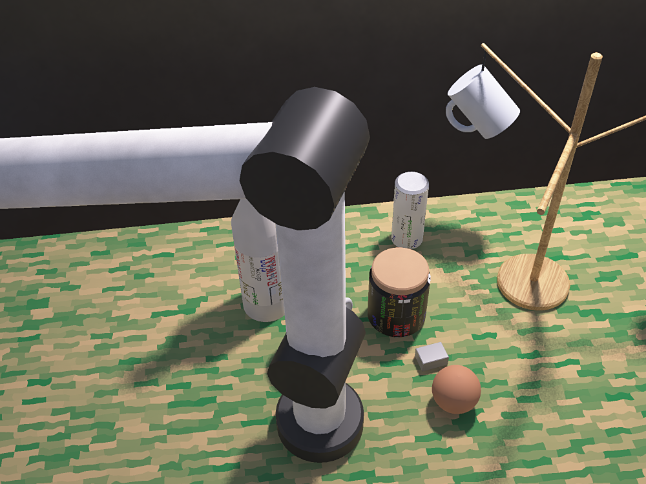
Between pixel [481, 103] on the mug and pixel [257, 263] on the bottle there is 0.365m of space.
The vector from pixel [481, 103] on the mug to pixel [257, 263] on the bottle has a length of 0.365m.
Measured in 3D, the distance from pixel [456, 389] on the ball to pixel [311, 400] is 0.201m.
